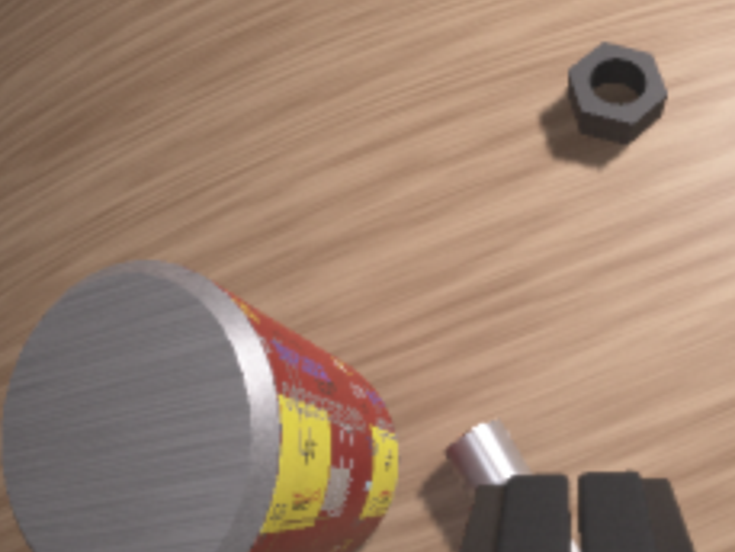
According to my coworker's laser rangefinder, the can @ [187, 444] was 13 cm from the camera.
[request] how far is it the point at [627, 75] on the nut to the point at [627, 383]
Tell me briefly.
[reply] I get 11.7 cm.
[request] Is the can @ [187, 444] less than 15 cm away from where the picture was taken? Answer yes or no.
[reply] yes
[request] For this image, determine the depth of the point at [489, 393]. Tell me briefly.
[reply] It's 22.7 cm away.
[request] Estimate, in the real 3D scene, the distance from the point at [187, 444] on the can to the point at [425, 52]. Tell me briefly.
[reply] Straight line: 19.8 cm.
